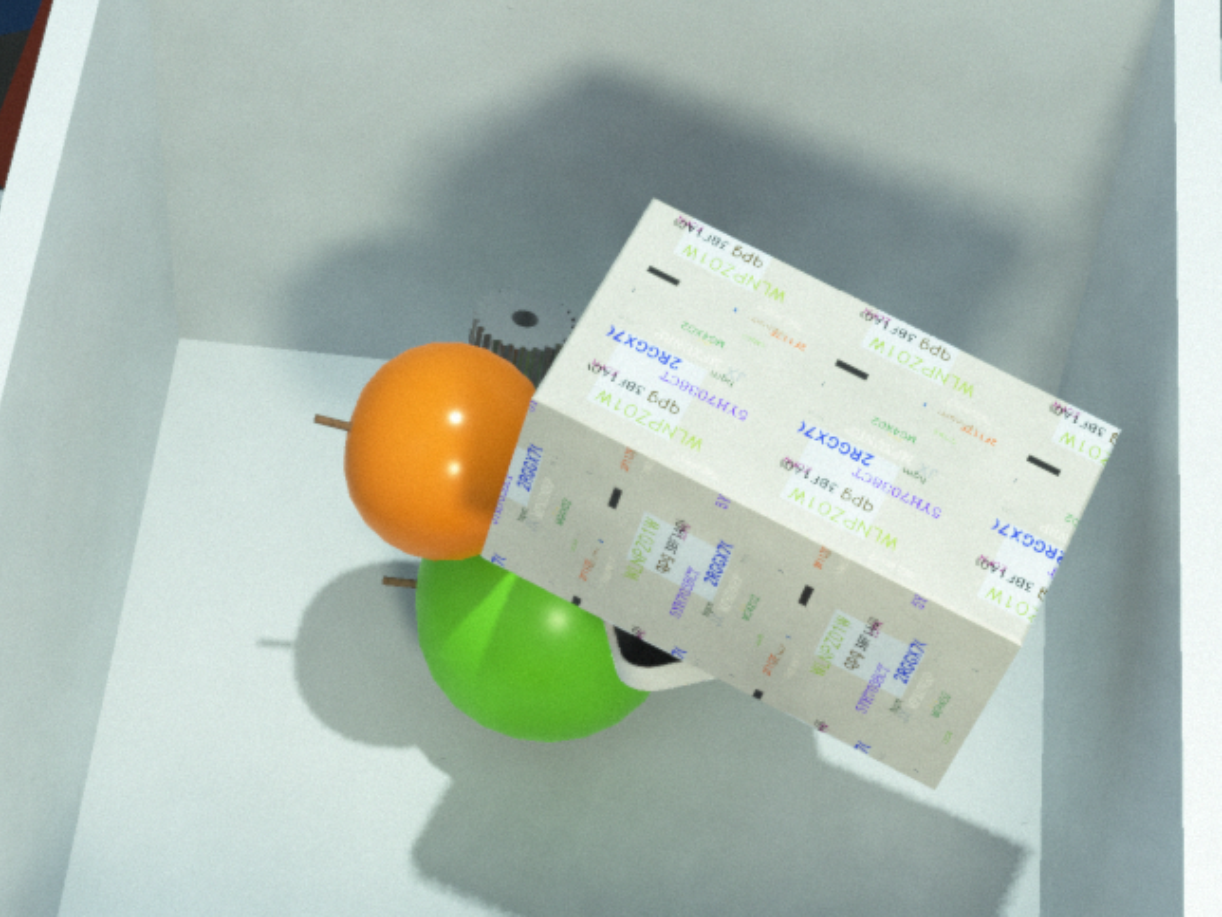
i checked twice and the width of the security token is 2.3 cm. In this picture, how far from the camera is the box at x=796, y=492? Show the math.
Real size ≈ 12.8 cm
Edge pixels: (549, 370), (1035, 613)
Size in the image = √((1035 - 549)² + (613 - 370)²) = 543 px
Focal length ≈ 3370 px
Distance = focal length × real size / size in the image = 3370 × 12.8 / 543 = 79.4 cm
